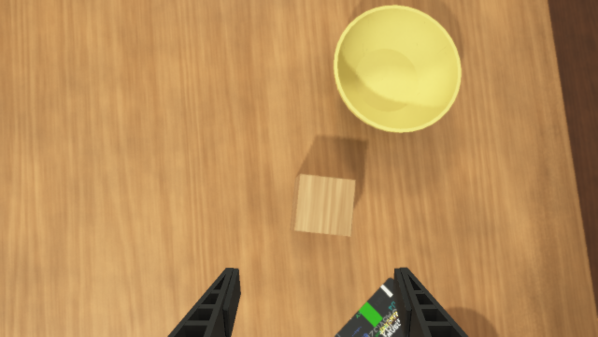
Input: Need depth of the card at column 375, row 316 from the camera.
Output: 41.7 centimeters
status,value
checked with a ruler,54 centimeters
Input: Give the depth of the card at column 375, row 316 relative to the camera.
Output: 54 centimeters
